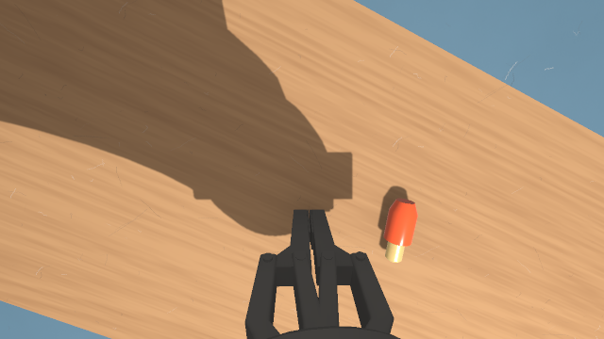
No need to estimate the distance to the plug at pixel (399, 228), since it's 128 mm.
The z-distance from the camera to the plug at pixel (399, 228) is 128 mm.
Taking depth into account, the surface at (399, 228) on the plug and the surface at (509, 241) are 73 mm apart.
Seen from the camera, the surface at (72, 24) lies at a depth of 118 mm.
